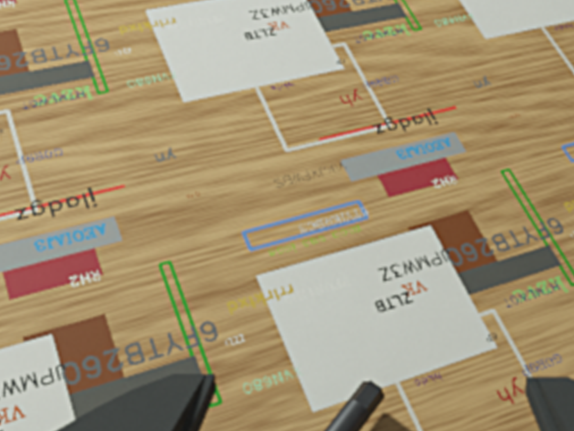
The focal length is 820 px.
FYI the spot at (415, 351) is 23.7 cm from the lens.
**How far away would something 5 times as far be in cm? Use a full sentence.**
It works out to 118.5cm.

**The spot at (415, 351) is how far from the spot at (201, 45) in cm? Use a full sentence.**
Taking depth into account, the spot at (201, 45) and the spot at (415, 351) are 13.8cm apart.

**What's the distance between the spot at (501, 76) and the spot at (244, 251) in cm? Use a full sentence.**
The Euclidean distance from the spot at (501, 76) to the spot at (244, 251) measures 12.4cm.

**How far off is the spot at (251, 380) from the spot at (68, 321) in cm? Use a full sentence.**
Taking depth into account, the spot at (68, 321) and the spot at (251, 380) are 5.4cm apart.

